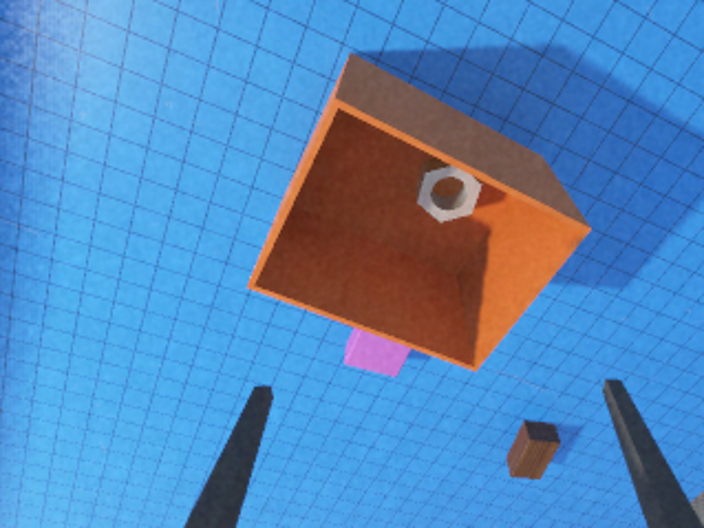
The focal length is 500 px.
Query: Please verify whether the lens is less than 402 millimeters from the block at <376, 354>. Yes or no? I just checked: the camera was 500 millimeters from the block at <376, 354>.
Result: no
